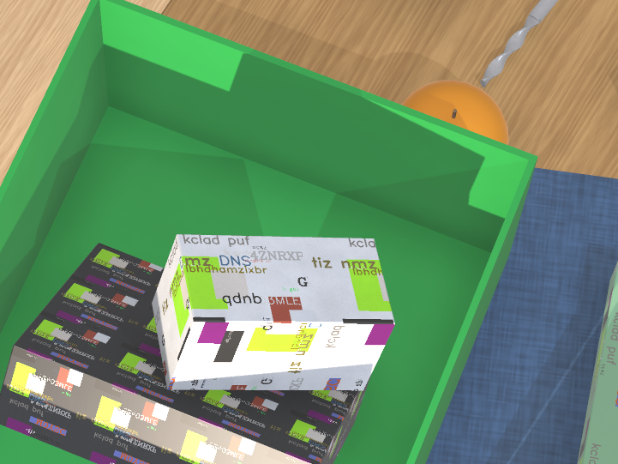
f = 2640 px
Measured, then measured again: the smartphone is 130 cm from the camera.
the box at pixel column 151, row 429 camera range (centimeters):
160
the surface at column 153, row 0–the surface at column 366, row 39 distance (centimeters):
96
